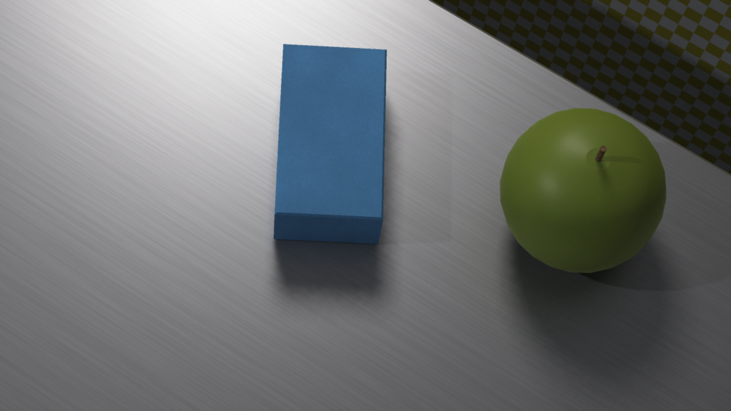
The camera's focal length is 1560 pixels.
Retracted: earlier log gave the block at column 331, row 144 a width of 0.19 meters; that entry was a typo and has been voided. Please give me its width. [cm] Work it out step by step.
Depth ≈ 66.1 cm
Edge pixels: (278, 141), (384, 146)
Span in the image = √((384 − 278)² + (146 − 141)²) = 106 px
Physical span = depth × span in the image ÷ focal length = 66.1 × 106 ÷ 1560 = 4.5 cm
